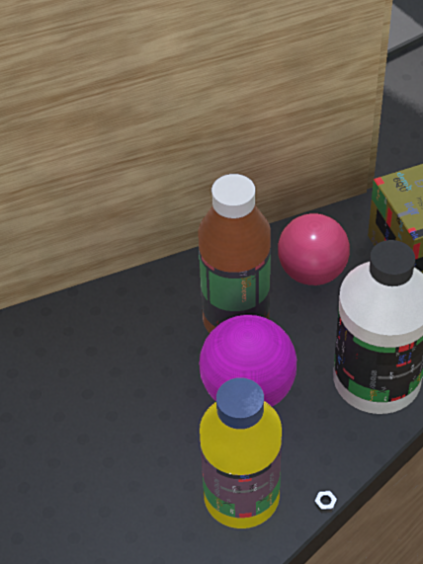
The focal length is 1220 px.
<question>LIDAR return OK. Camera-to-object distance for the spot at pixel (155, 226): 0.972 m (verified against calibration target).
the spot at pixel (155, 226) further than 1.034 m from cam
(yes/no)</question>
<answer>no</answer>
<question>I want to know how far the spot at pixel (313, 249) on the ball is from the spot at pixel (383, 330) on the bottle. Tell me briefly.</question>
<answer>I get 0.131 m.</answer>
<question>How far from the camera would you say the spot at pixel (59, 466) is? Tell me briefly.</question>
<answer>0.885 m from the camera.</answer>
